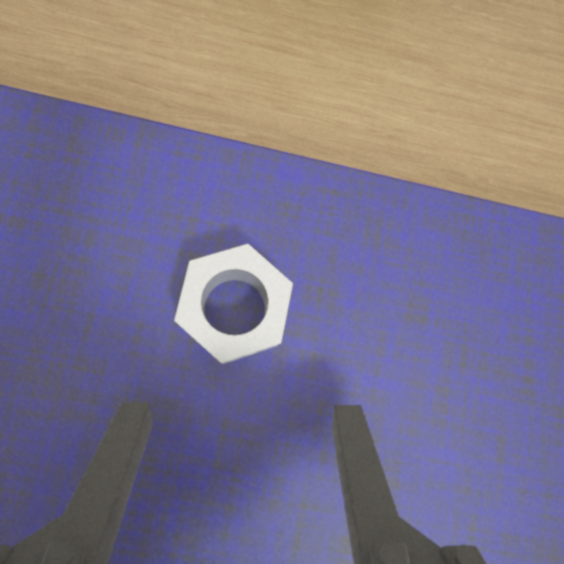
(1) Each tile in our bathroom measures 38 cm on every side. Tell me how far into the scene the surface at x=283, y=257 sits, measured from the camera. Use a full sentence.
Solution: The camera is separated from the surface at x=283, y=257 by 15.6 cm.
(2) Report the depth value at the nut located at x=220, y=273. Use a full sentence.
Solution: The nut located at x=220, y=273 sits 13.7 cm from the camera.
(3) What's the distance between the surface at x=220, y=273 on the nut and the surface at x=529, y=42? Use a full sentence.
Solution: The 3D distance between the surface at x=220, y=273 on the nut and the surface at x=529, y=42 comes to 142.6 cm.
